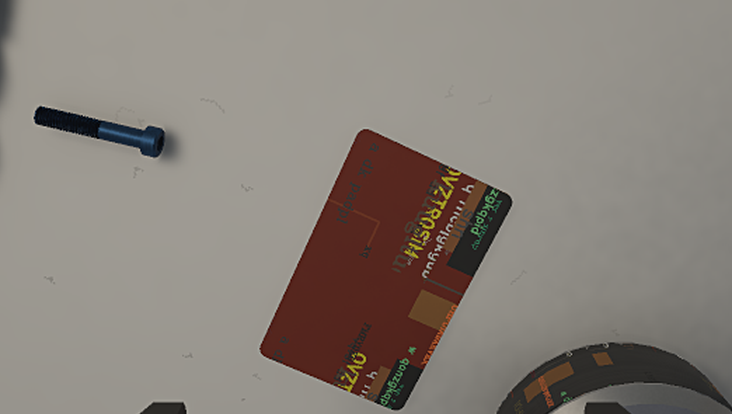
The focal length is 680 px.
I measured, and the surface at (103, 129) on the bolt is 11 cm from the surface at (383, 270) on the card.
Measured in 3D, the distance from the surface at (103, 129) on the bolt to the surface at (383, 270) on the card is 11 cm.
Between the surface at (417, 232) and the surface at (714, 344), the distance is 12.4 cm.
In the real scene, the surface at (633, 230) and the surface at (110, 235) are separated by 19.3 cm, point to point.
